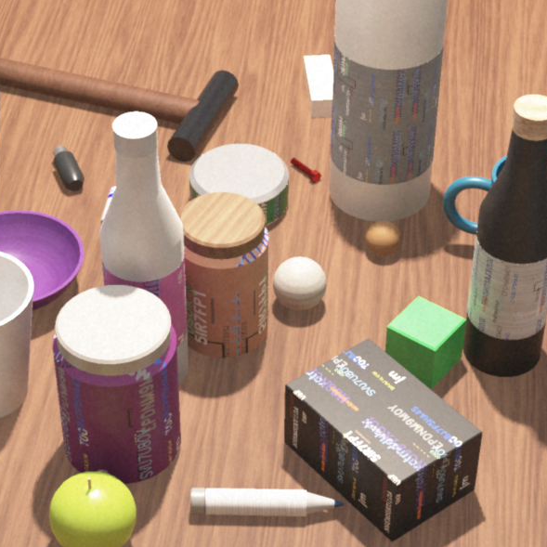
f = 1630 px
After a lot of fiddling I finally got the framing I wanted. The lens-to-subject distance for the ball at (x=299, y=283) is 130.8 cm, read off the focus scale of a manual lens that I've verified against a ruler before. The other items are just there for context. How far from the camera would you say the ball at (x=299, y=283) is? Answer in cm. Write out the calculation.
Depth = 130.8 cm (from the question)
No estimate is needed, so the answer is 130.8 cm.
